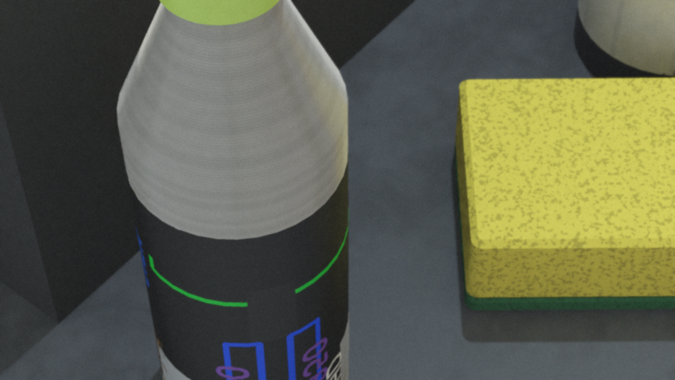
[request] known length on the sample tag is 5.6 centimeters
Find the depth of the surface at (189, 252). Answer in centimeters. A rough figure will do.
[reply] about 37 centimeters
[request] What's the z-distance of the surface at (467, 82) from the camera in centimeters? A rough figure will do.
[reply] about 49 centimeters
